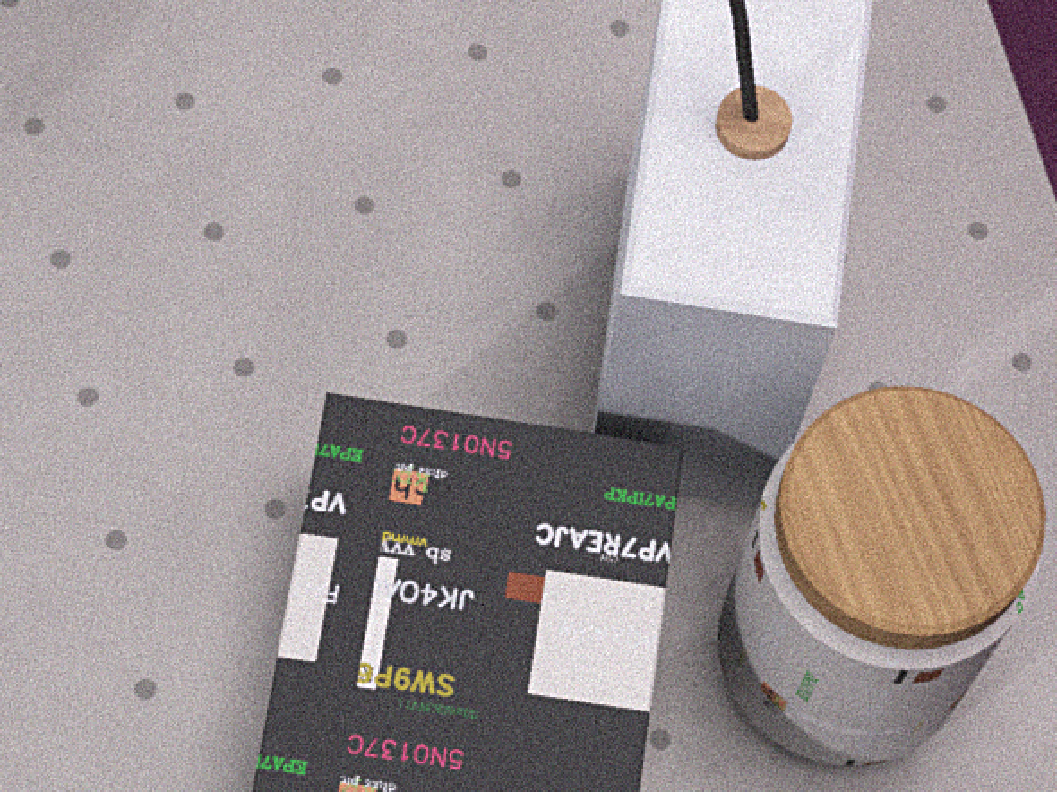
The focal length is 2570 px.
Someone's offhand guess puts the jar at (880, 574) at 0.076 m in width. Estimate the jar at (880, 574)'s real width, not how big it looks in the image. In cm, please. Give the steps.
Distance ≈ 66.2 cm
Edge pixels: (762, 498), (992, 651)
Apparent size = √((992 - 762)² + (651 - 498)²) = 276 px
Actual size = distance · apparent size / focal length = 66.2 · 276 / 2570 = 7.1 cm
